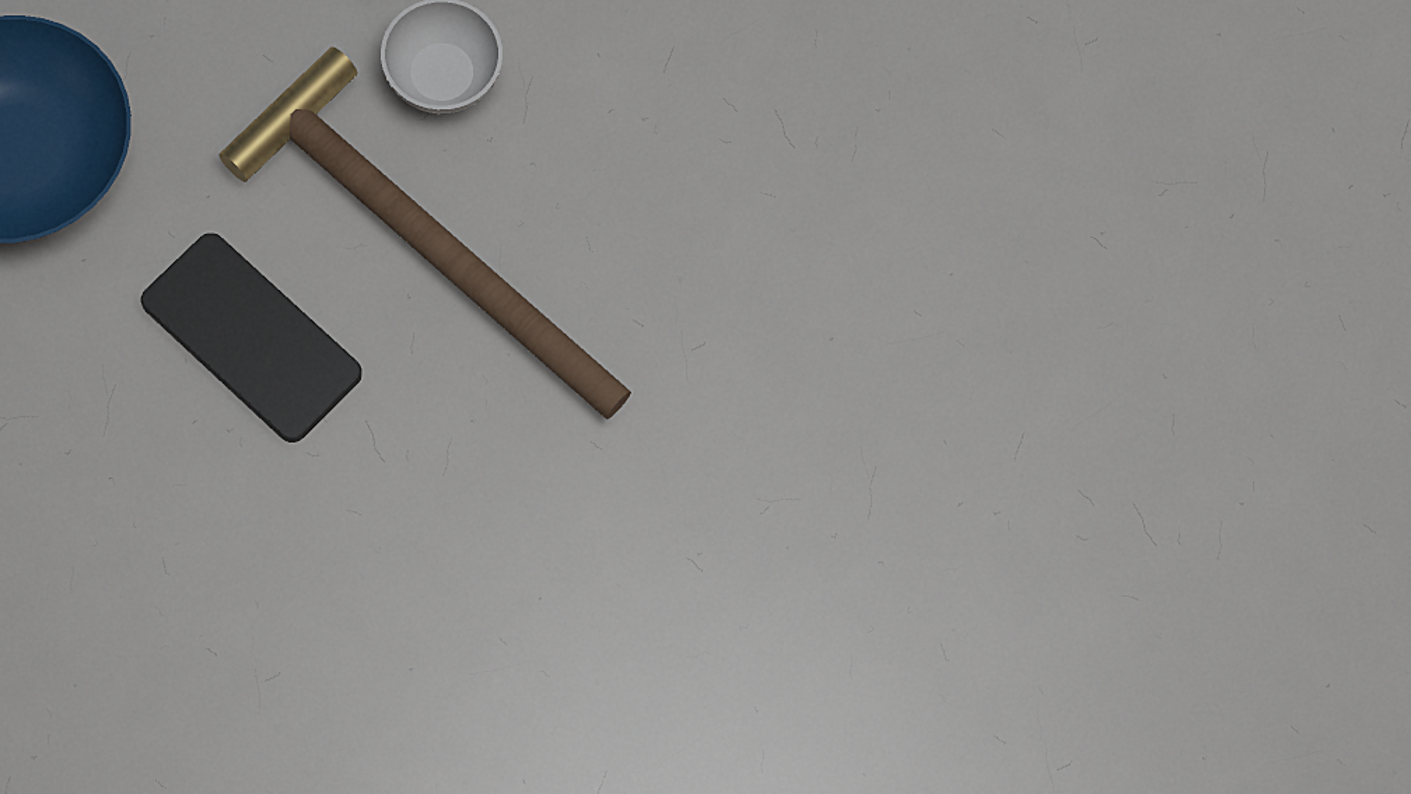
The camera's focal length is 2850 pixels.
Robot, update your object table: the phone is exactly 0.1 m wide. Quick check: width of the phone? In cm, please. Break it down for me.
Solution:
True size ≈ 10.0 cm (from the question)
Answer: 10.0 cm
